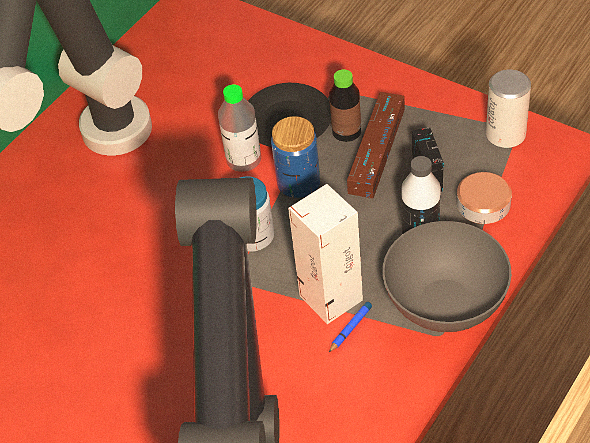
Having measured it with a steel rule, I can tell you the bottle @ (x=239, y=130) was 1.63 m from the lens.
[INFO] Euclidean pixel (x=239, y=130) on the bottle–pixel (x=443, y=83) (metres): 0.34
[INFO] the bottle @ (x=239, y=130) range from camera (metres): 1.63
